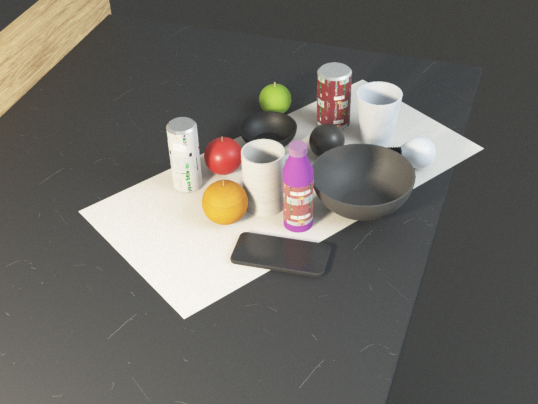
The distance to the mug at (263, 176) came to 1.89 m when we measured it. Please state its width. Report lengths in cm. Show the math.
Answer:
Depth ≈ 189.0 cm, as given
Endpoints: (242, 178), (282, 178)
Span in pixels = 282 - 242 = 40 px
Focal length ≈ 840 px
Actual span = depth * span in pixels / focal length = 189.0 * 40 / 840 = 9.0 cm
